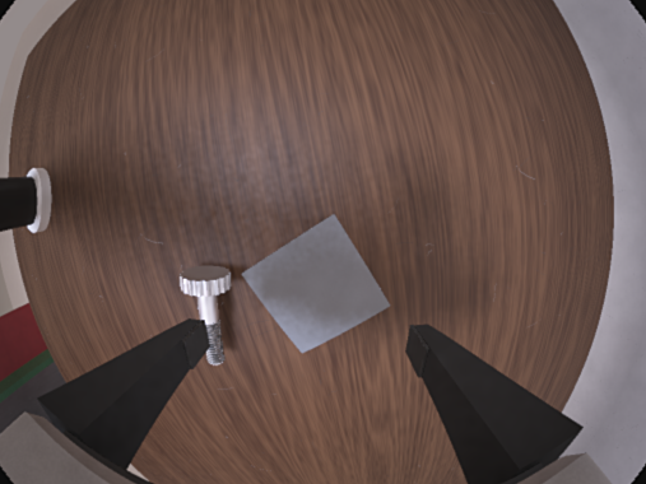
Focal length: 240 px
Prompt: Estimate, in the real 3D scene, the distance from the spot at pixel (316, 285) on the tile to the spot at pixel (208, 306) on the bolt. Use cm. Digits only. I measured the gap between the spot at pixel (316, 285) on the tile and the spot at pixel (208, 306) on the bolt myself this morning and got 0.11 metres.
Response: 11

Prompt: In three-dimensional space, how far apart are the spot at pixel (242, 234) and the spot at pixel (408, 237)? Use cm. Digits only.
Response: 16.6

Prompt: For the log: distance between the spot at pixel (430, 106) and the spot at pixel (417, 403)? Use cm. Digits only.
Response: 37.4

